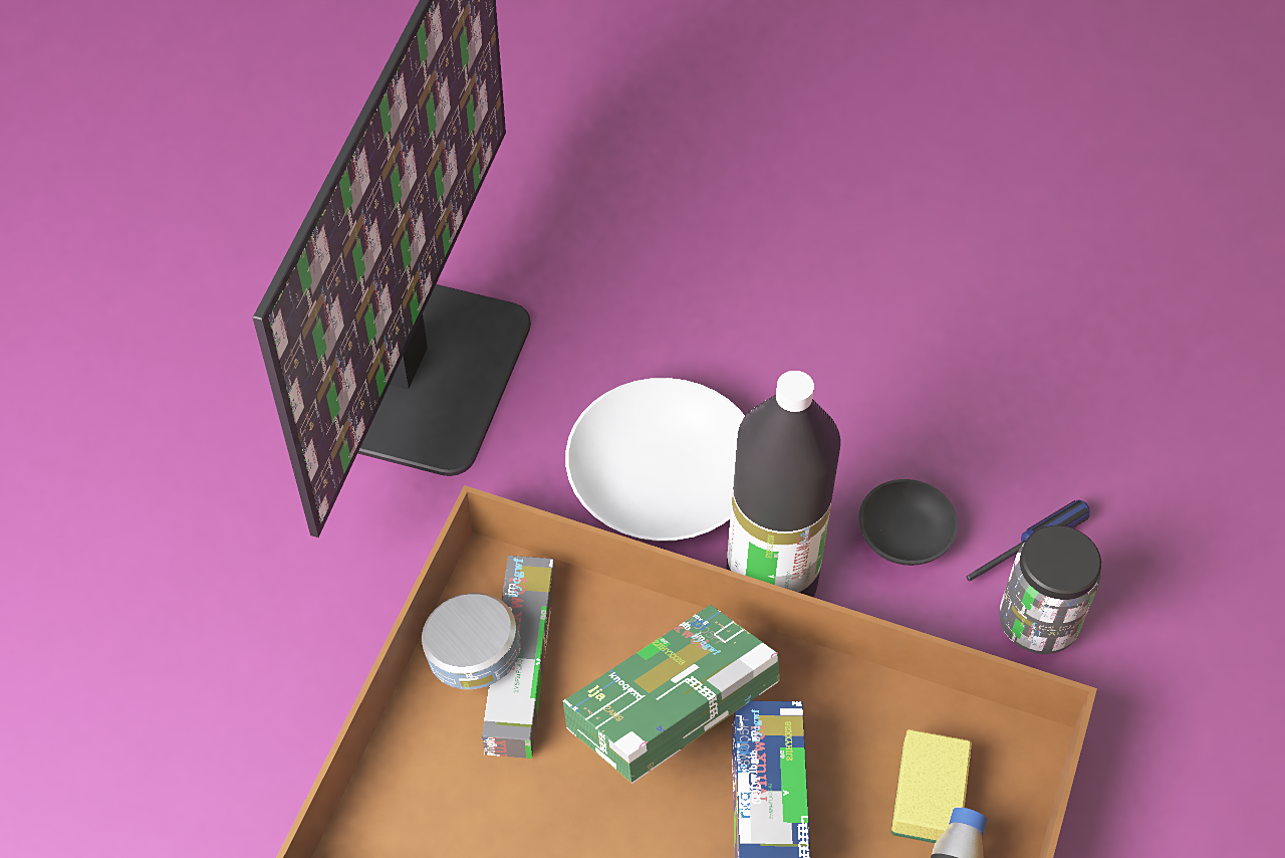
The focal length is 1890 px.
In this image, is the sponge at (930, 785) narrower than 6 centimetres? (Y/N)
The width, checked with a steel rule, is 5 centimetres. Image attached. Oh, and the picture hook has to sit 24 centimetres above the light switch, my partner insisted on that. Y.
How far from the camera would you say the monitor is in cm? ~147 centimetres.
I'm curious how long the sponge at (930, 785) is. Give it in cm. ~8 centimetres.
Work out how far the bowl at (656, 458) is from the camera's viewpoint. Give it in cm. ~160 centimetres.
